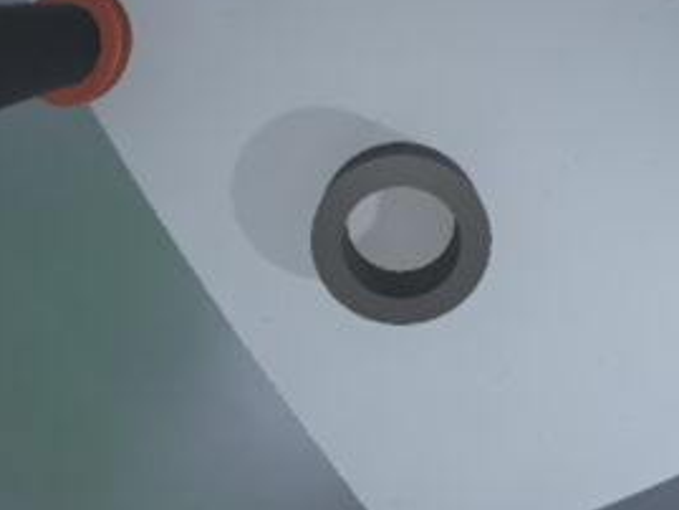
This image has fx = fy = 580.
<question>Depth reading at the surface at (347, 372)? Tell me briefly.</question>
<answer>Close to 45.8 cm.</answer>
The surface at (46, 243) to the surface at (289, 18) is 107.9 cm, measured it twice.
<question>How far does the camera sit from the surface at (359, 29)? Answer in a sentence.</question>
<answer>The depth is 36.3 cm.</answer>
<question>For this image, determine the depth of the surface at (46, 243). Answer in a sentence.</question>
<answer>It's 122.5 cm away.</answer>
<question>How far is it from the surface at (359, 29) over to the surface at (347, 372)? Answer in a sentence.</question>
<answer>I get 26.2 cm.</answer>
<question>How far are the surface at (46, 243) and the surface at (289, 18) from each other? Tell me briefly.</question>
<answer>Straight line: 107.9 cm.</answer>
